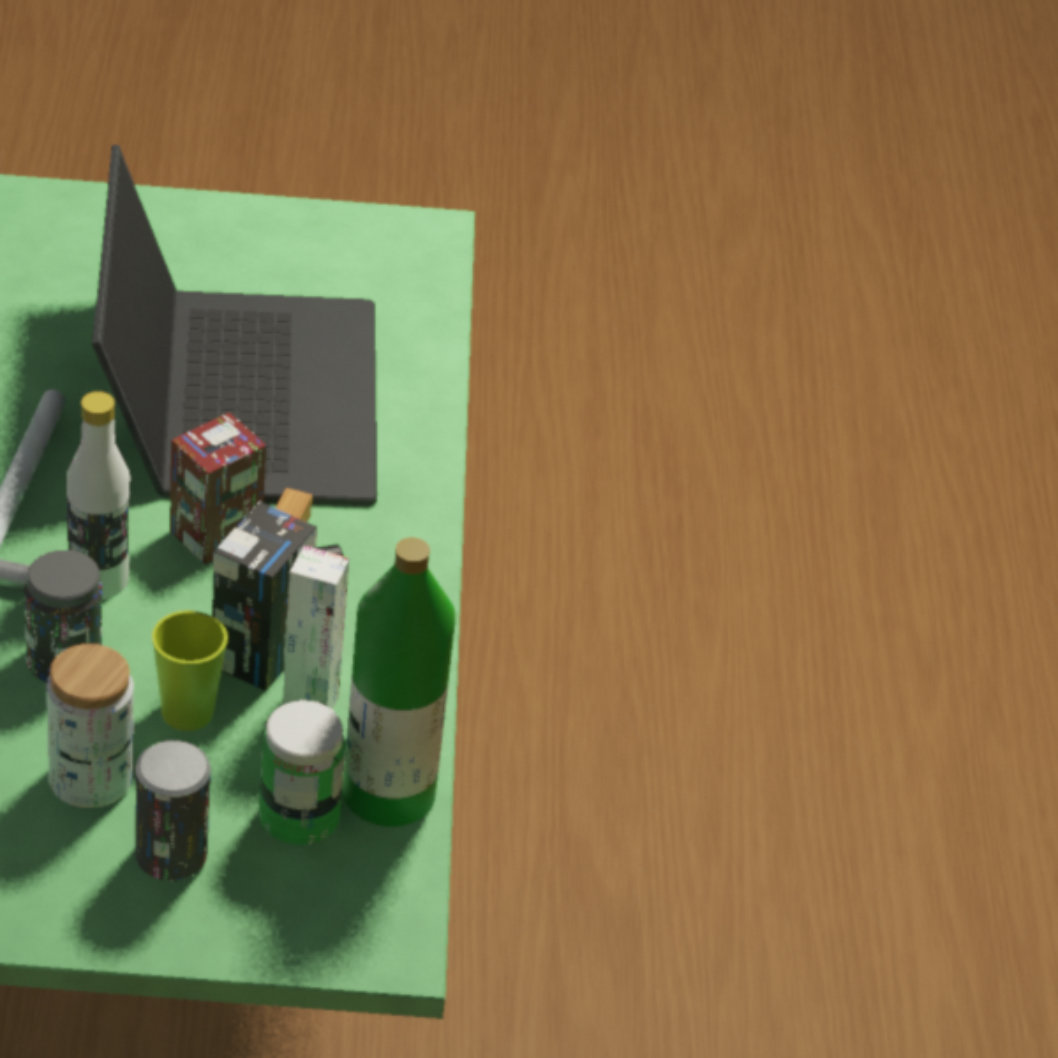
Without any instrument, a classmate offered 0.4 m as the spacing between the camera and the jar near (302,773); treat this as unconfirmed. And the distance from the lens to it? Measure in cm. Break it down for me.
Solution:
Real size ≈ 7.3 cm
Opposite edges: (261, 770), (342, 775)
Size in pixels = √((342 - 261)² + (775 - 770)²) = 81 px
Focal length ≈ 2970 px
Distance = focal length × real size / size in pixels = 2970 × 7.3 / 81 = 267.7 cm
